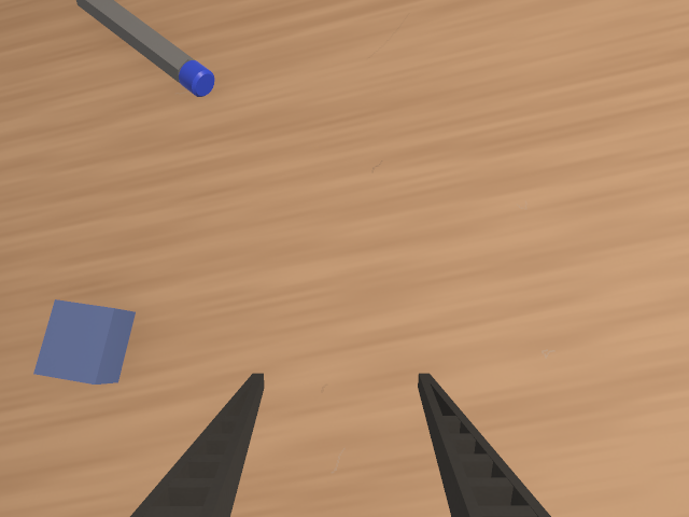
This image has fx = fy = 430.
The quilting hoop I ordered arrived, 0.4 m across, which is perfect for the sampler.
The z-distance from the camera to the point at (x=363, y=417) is 0.134 m.
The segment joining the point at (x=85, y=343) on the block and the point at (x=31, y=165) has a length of 0.082 m.
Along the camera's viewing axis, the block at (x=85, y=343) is 0.137 m out.
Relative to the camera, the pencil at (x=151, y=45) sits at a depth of 0.163 m.
